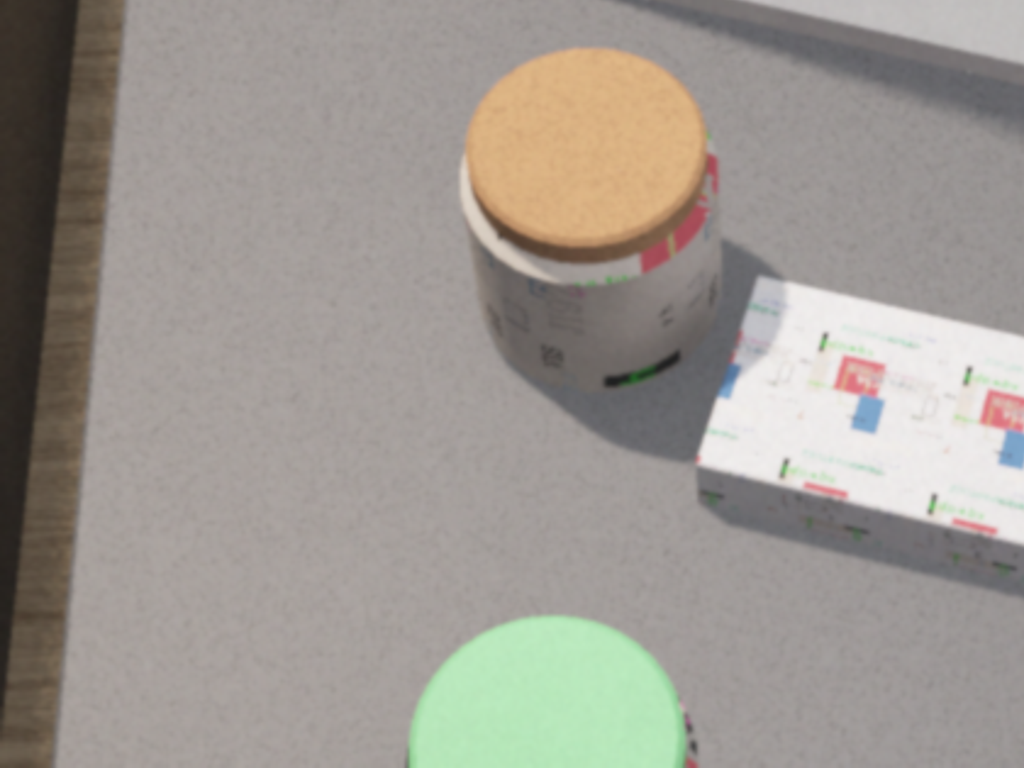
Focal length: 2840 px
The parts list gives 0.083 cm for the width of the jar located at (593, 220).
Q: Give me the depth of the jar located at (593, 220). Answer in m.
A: Roughly 0.919 m from the viewpoint.
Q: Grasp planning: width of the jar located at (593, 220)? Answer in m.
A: That 0.083 cm doesn't fit this picture. I'd estimate 0.083 m.
